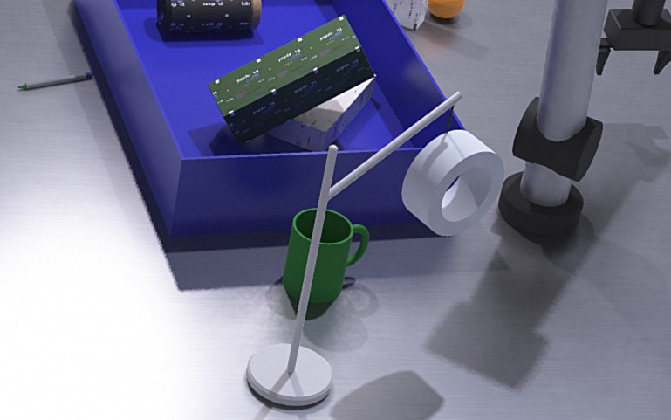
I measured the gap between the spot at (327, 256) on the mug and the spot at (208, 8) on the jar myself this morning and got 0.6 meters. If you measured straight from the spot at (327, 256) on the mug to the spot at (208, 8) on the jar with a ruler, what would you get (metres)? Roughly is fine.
Straight line: 0.6 meters.
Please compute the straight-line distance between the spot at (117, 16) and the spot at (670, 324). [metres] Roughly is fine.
I get 0.8 meters.
